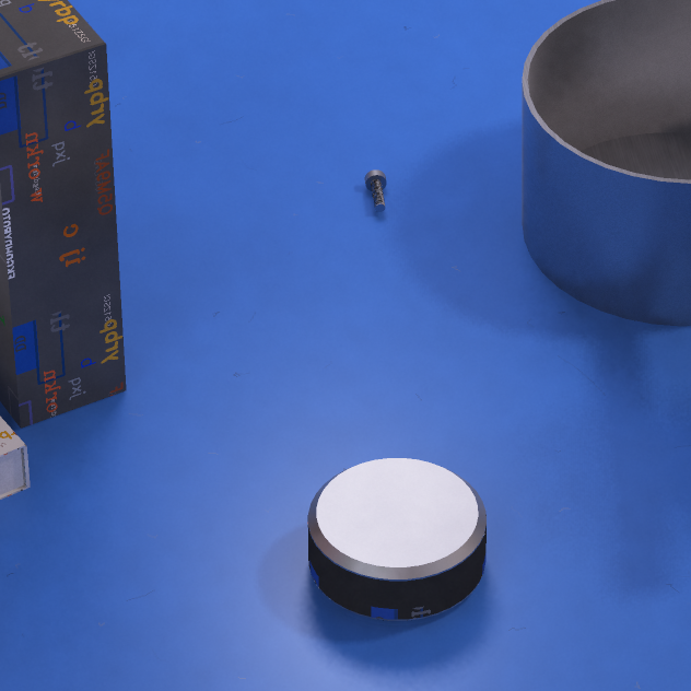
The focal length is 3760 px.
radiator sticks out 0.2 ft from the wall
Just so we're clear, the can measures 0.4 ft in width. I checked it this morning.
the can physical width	0.4 ft
